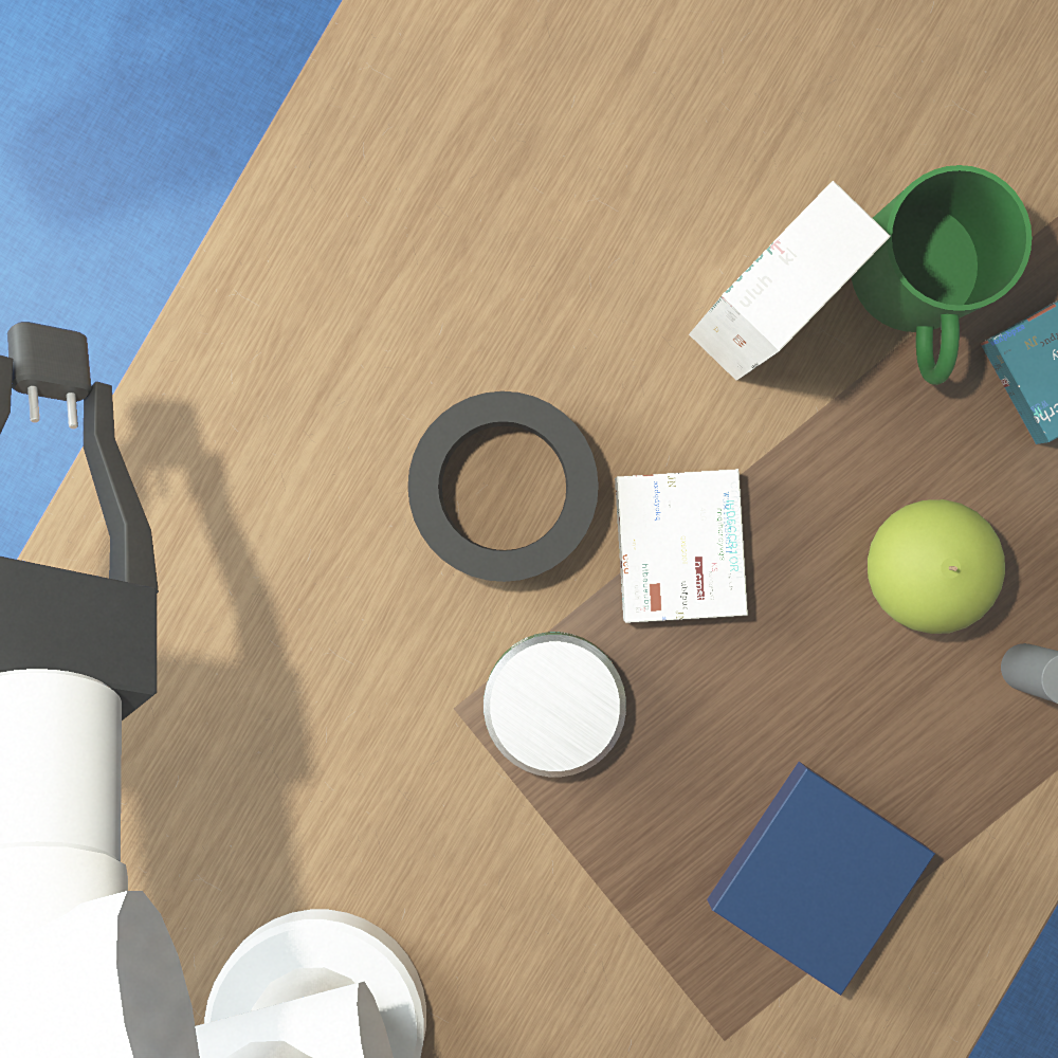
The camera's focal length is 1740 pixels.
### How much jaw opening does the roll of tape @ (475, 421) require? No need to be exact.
approx. 0.11 m

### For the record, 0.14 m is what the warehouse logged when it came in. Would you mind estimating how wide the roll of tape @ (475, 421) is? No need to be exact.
0.14 m

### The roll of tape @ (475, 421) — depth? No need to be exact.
approx. 1.28 m

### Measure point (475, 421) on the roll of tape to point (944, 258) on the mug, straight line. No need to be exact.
approx. 0.39 m

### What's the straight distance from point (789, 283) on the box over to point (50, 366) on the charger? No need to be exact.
approx. 0.46 m

